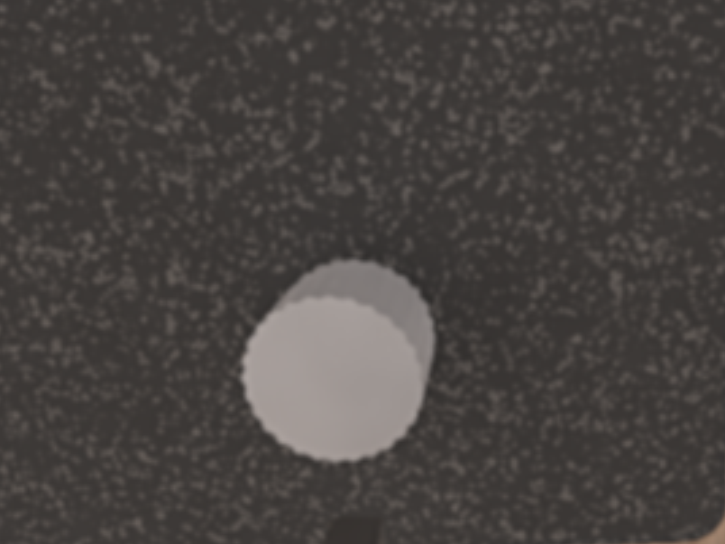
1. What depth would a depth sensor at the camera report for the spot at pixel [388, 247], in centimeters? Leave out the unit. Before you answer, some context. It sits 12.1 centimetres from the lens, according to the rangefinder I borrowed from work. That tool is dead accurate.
12.1
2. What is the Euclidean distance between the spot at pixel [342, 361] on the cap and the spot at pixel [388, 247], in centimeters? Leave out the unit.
2.3
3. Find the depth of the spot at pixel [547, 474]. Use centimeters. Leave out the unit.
12.8
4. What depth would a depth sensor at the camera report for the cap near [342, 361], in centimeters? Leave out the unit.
10.8
